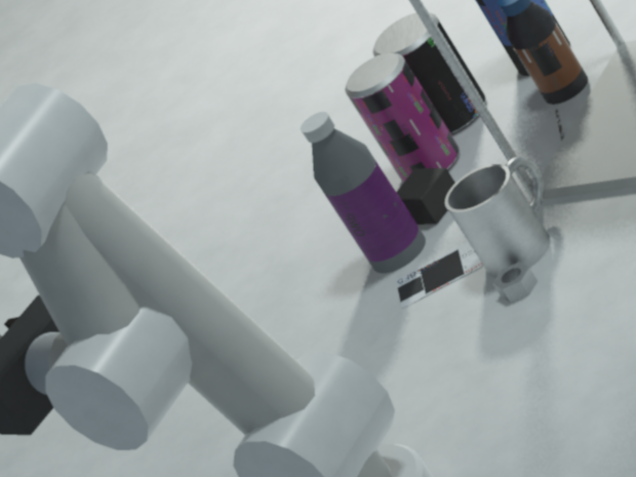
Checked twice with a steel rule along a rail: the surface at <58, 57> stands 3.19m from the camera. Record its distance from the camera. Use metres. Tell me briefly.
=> Depth: 3.19m.
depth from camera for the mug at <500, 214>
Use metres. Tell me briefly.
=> It's 2.35m away.
